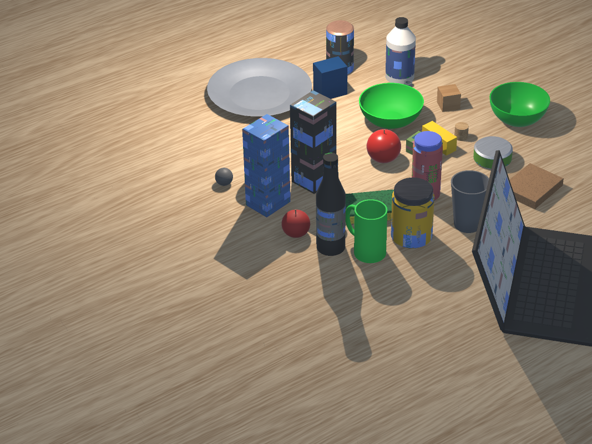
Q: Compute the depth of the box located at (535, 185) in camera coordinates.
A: 3.17 m
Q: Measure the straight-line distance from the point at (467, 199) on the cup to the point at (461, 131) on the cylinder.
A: 0.35 m
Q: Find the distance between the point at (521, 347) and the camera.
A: 2.81 m
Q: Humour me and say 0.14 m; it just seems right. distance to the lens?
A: 2.81 m
